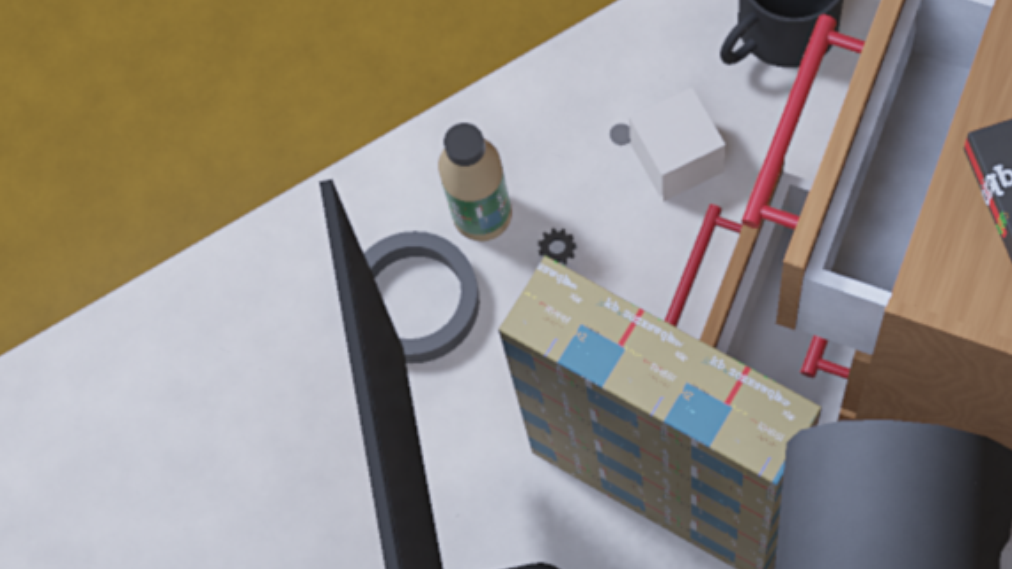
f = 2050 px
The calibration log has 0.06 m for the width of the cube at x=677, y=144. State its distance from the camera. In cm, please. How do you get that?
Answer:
True size ≈ 6.0 cm (your figure)
Edges: (640, 162), (713, 126)
Apparent size = √((713 - 640)² + (162 - 126)²) = 81 px
Distance from the camera = focal length · true size / apparent size = 2050 · 6.0 / 81 = 151.9 cm
